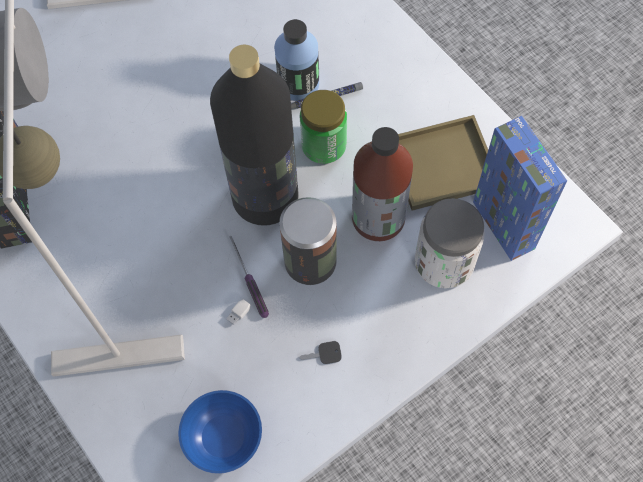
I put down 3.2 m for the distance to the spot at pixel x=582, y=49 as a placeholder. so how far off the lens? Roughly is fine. That's 2.41 m.
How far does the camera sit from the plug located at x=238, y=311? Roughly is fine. About 1.17 m.
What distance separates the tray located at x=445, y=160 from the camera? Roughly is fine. I'd say 1.26 m.
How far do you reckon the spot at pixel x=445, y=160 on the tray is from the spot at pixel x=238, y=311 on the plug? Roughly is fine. Somewhere around 0.34 m.
